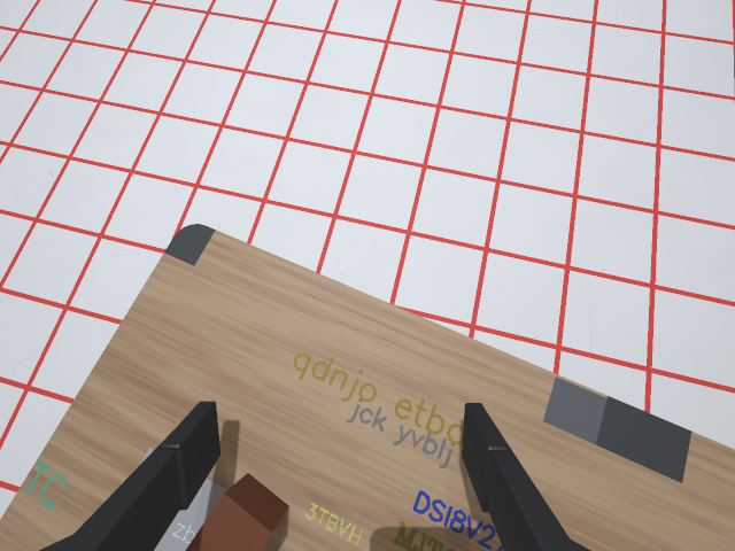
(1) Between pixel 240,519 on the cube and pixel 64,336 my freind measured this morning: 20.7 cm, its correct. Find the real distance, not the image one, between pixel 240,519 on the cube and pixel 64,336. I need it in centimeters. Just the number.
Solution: 20.7
